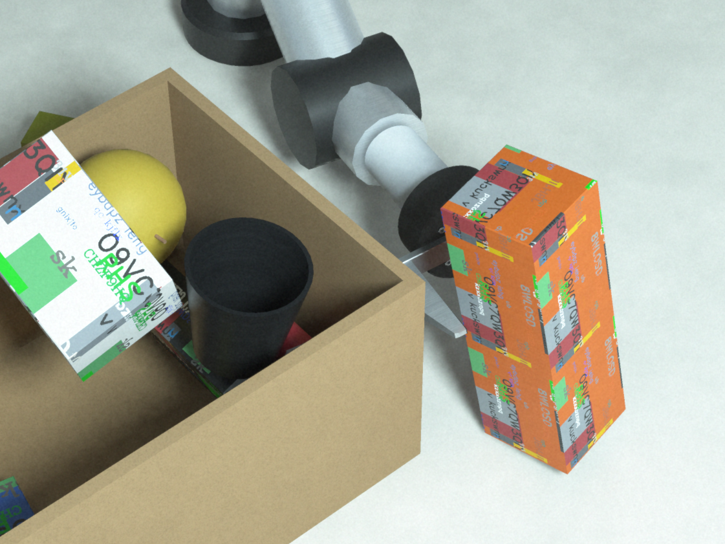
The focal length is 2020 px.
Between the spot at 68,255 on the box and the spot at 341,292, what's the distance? Measured point to point, the spot at 68,255 on the box and the spot at 341,292 are 0.19 m apart.
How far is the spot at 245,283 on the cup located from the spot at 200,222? From the spot at 245,283 on the cup to the spot at 200,222 it is 0.15 m.
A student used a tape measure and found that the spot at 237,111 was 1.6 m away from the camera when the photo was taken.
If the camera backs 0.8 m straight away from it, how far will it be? It works out to 2.4 m.
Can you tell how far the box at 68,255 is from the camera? Along the camera's viewing axis, the box at 68,255 is 1.22 m out.
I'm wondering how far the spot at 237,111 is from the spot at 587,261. Measured point to point, the spot at 587,261 and the spot at 237,111 are 0.44 m apart.
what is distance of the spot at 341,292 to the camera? The camera sees the spot at 341,292 at a depth of 1.32 m.
